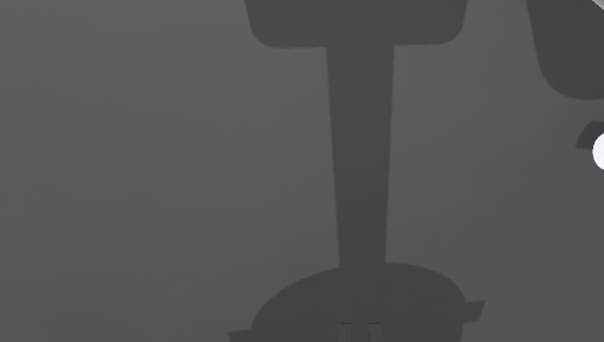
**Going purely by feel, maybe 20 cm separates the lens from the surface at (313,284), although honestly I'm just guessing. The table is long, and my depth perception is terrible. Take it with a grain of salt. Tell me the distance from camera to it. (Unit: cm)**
16.2 cm.

